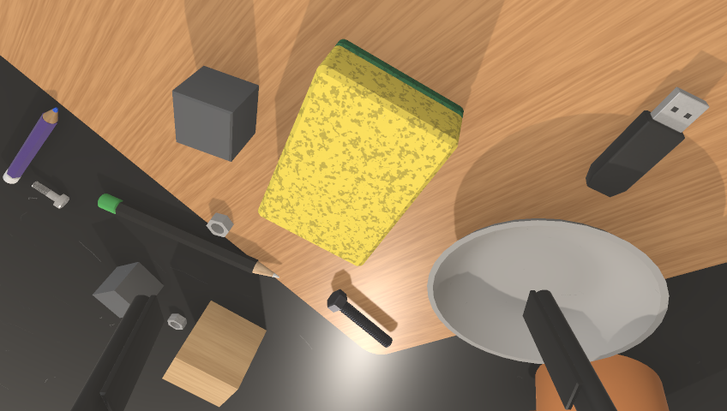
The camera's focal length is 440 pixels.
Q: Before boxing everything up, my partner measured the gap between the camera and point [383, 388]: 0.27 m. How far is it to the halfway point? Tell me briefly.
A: That comes to 0.135 m.
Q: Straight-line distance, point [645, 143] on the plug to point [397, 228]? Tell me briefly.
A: 0.089 m
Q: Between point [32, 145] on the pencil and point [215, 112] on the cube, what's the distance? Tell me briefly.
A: Straight line: 0.116 m.
